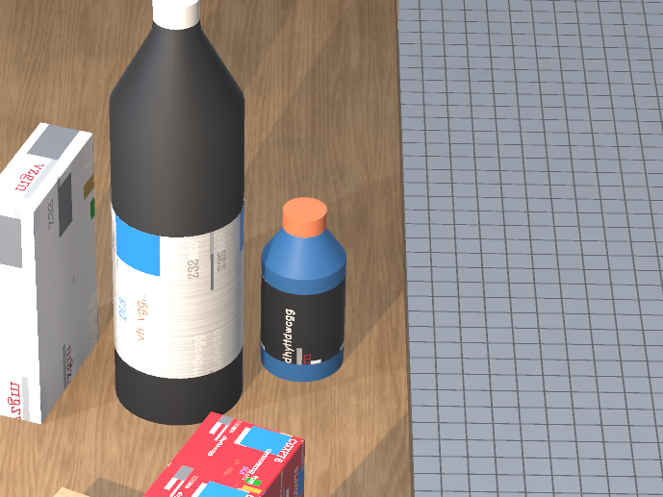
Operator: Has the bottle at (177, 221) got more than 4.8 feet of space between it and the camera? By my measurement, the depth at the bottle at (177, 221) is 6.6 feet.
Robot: Yes
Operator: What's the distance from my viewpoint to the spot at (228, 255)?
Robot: 6.7 feet
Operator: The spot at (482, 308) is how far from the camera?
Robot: 10.7 feet
